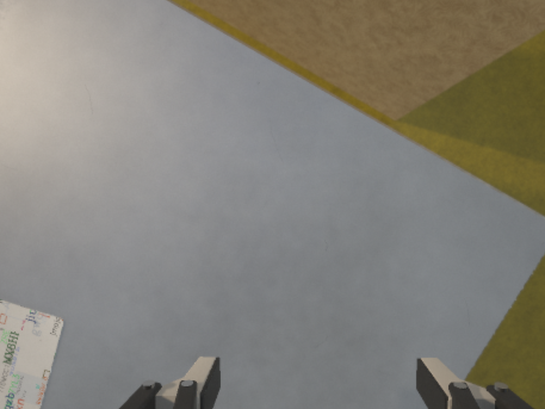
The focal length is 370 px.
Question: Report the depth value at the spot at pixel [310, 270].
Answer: 23.9cm

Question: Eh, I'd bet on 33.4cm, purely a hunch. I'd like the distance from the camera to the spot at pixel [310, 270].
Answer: 23.9cm

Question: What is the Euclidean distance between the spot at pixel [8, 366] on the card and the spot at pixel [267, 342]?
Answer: 17.3cm

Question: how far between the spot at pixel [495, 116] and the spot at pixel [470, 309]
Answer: 98.8cm

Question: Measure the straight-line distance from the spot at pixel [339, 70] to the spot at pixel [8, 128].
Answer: 80.9cm

